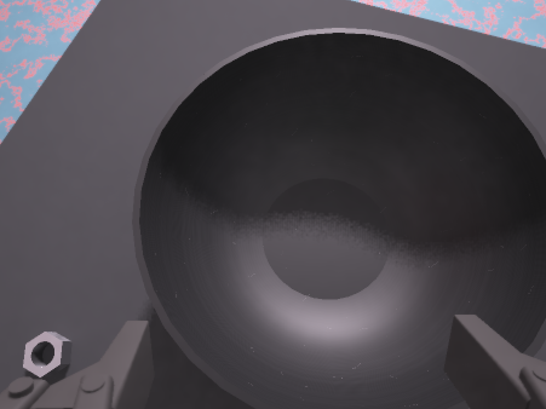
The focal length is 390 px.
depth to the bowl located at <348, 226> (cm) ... 22
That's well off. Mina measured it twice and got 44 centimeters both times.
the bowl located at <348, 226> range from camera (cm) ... 44
